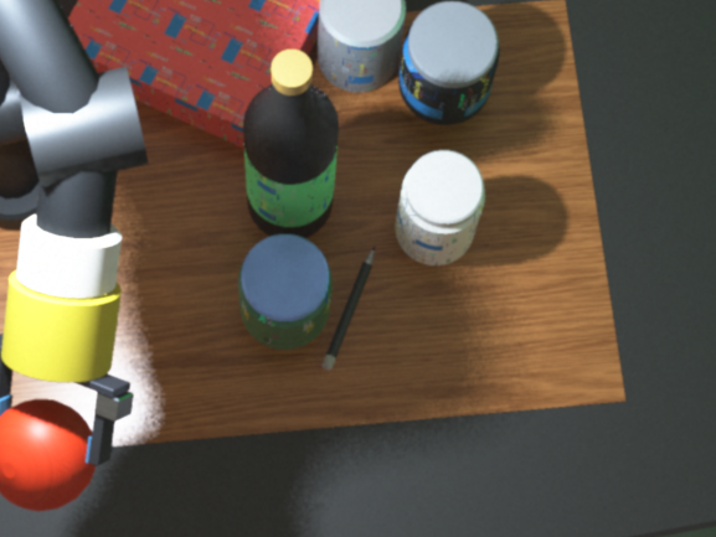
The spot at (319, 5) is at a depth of 5.4 feet.
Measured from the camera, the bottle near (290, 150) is 4.7 feet away.
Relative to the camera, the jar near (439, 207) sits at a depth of 5 feet.
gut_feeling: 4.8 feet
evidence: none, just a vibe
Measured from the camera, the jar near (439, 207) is 5 feet away.
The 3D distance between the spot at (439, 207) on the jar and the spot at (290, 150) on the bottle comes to 0.5 feet.
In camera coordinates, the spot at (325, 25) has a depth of 5.2 feet.
